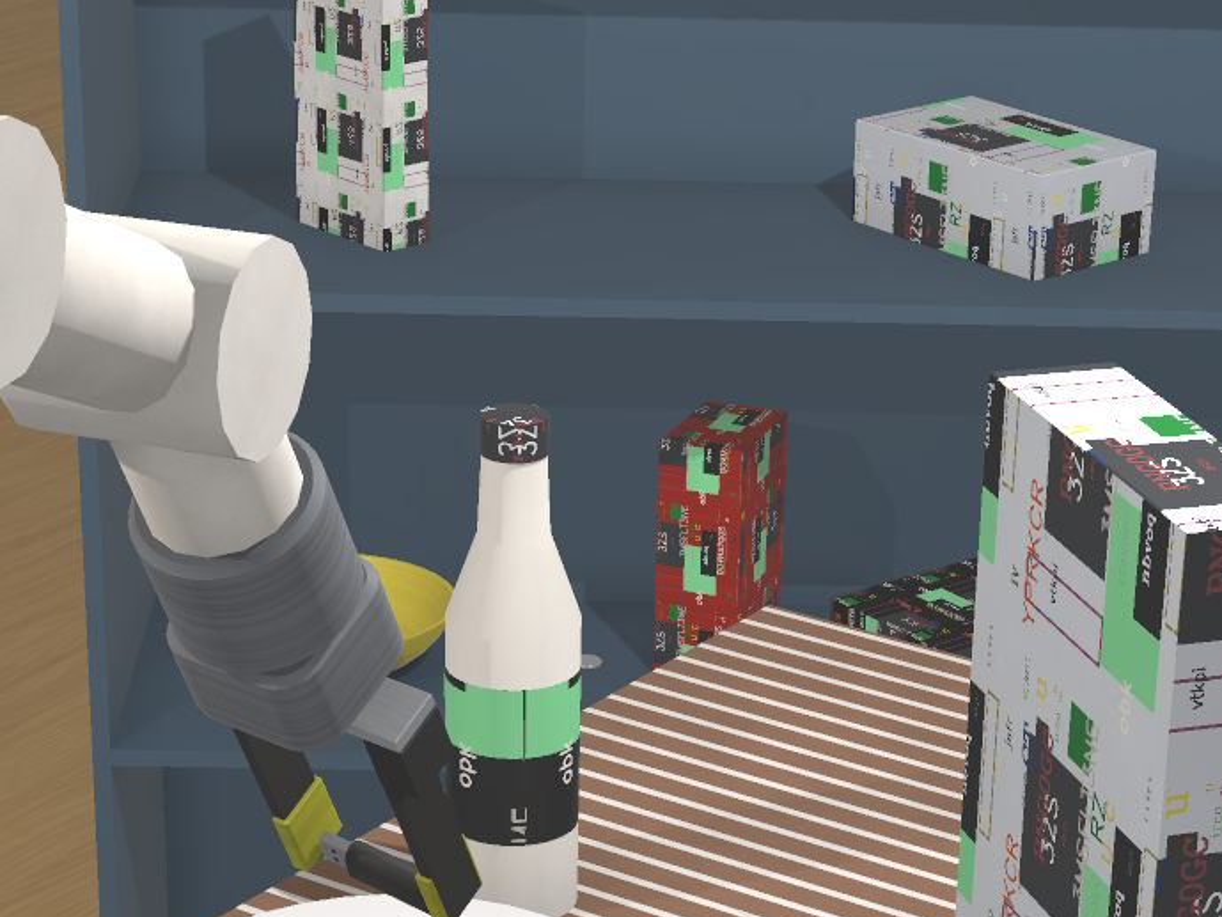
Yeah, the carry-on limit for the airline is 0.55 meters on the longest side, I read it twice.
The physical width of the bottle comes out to 0.06 meters.
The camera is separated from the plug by 1.28 meters.
